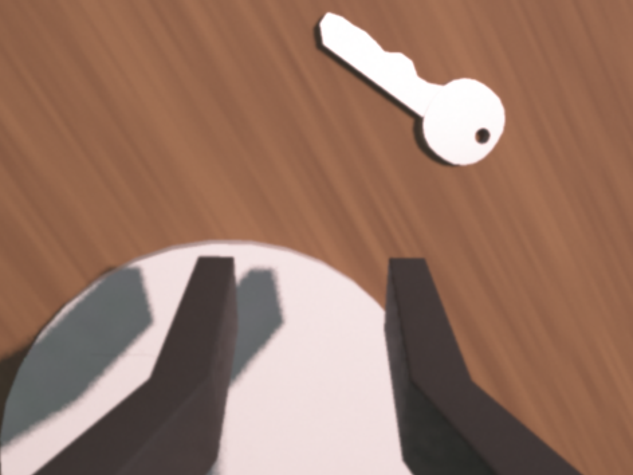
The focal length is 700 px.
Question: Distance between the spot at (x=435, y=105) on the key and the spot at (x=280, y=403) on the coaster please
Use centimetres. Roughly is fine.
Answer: 8cm

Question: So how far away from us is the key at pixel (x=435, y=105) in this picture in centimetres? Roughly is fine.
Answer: 16cm

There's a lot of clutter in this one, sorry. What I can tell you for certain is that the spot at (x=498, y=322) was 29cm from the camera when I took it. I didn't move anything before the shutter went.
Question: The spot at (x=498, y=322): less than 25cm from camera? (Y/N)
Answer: N

